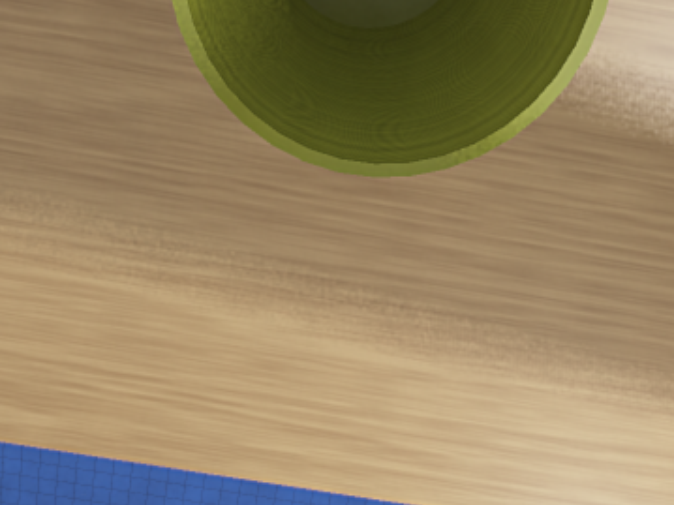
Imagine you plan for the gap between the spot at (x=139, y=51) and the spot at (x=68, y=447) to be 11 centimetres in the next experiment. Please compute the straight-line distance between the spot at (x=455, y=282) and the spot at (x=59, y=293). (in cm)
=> 13.3
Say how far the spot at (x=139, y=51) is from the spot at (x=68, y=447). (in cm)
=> 14.6
